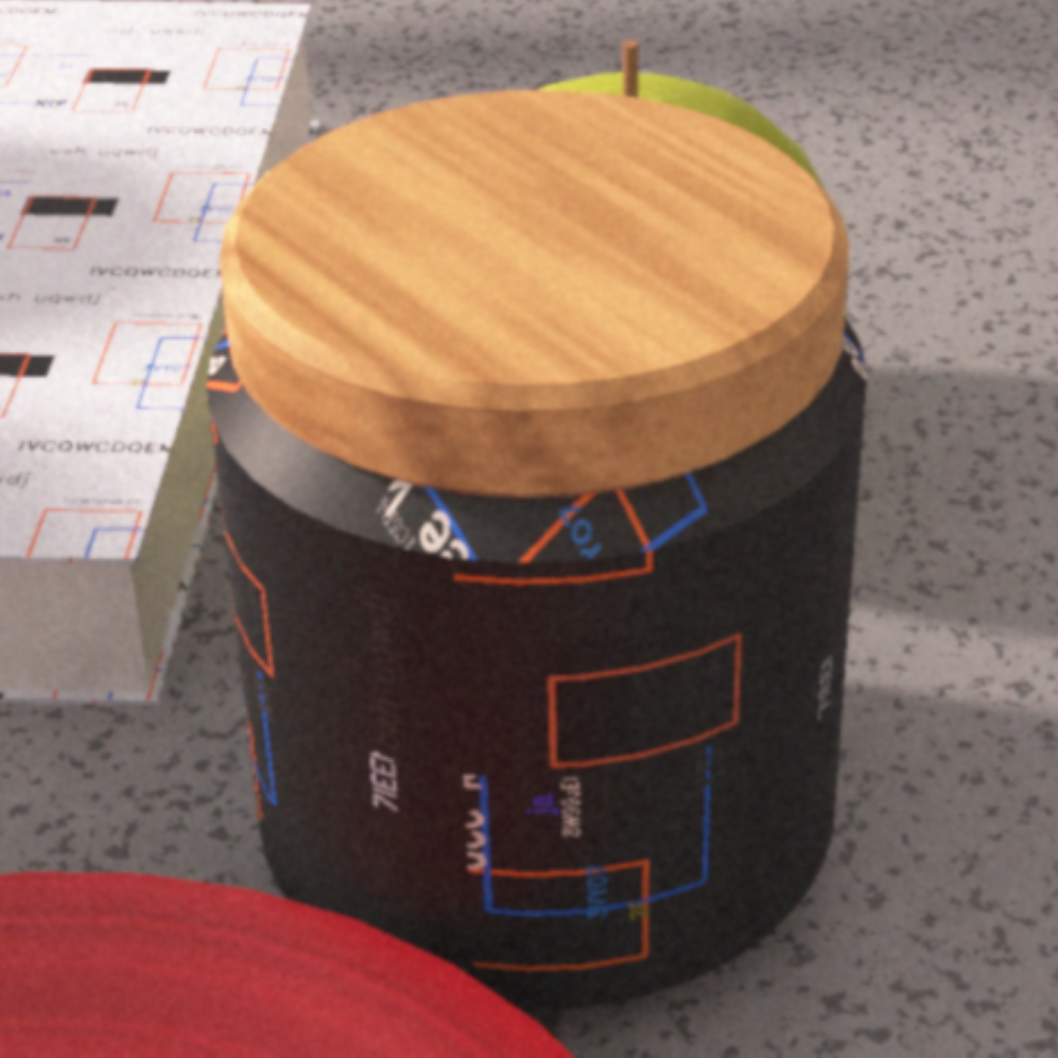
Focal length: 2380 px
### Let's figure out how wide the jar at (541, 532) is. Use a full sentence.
Width-wise, the jar at (541, 532) comes in at 3 inches.

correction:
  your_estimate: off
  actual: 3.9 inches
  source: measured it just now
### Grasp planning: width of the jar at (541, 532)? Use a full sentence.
The true width of the jar at (541, 532) is 3.9 inches.

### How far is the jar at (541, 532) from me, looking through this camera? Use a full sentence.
The range from the camera to the jar at (541, 532) is 13.4 inches.

